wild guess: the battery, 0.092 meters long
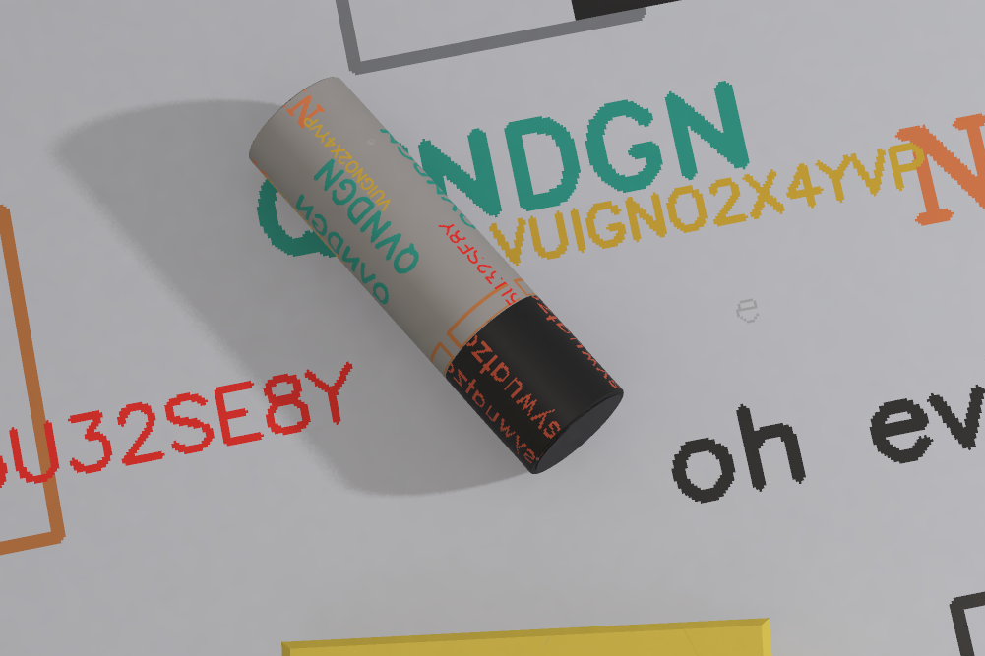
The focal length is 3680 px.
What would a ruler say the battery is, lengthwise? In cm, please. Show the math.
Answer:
Depth: about 54.3 cm
Edges: (283, 105), (585, 441)
Span in pixels = sqrt((585 - 283)^2 + (441 - 105)^2) = 452 px
True span = depth * span in pixels / focal length = 54.3 * 452 / 3680 = 6.7 cm
